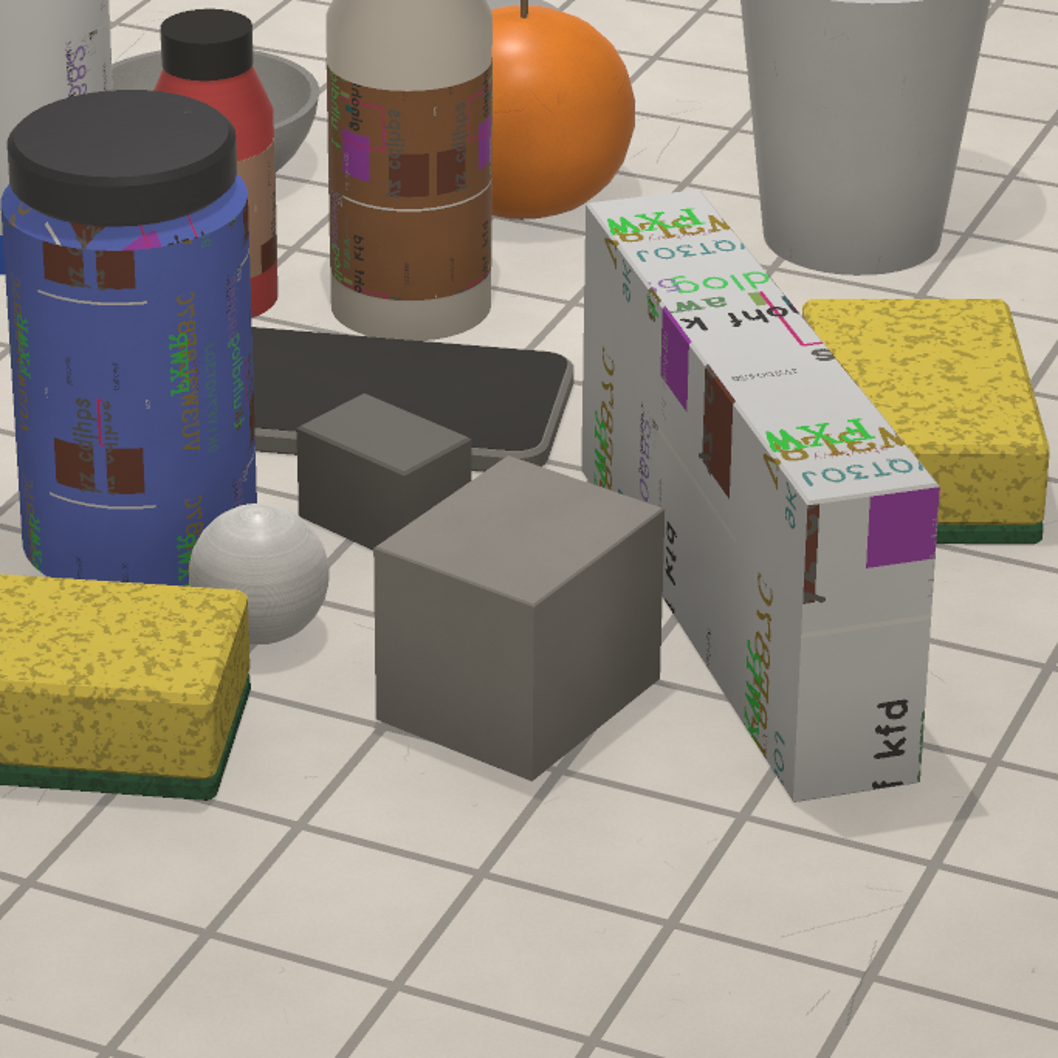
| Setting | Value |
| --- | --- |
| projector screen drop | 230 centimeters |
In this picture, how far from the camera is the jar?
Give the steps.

Real span ~ 14.0 cm
Edge pixels: (121, 90), (136, 581)
Span in pixels = sqrt((136 - 121)**2 + (581 - 90)**2) = 491 px
Focal length ~ 3710 px
Distance from the camera = focal length * real span / span in pixels = 3710 * 14.0 / 491 = 105.8 cm
